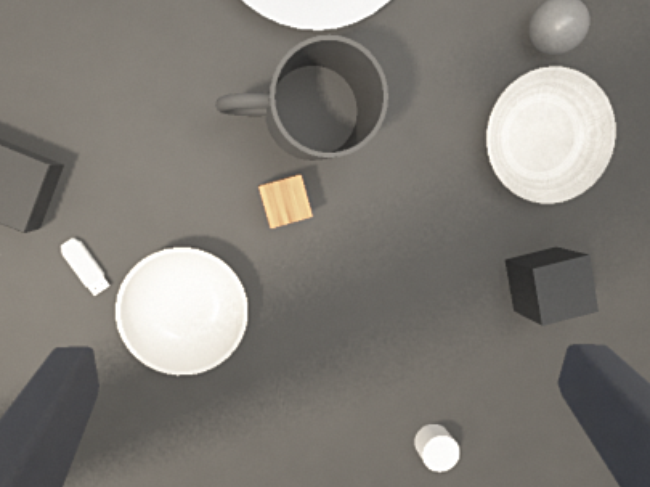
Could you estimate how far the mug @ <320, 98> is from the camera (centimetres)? Approx. 43.8 centimetres.
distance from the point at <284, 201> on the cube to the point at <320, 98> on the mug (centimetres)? Approx. 9 centimetres.
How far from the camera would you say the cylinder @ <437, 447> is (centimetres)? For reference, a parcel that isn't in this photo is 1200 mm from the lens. Approx. 46.9 centimetres.
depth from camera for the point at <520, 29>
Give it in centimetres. Approx. 45.8 centimetres.
